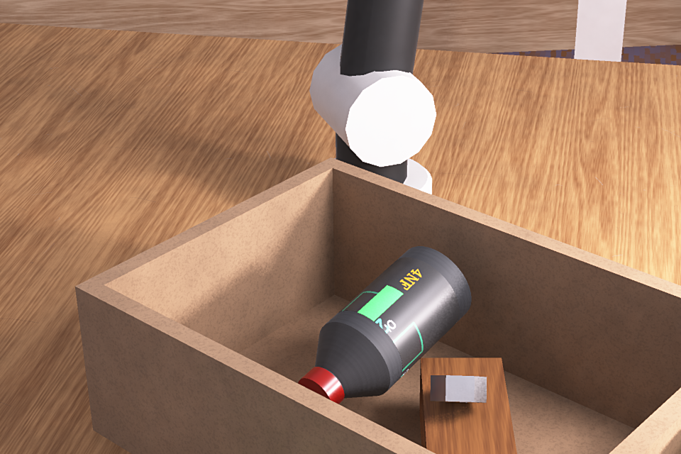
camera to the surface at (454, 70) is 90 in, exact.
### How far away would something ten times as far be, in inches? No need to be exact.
Going by the figure you gave, it's 900 in.

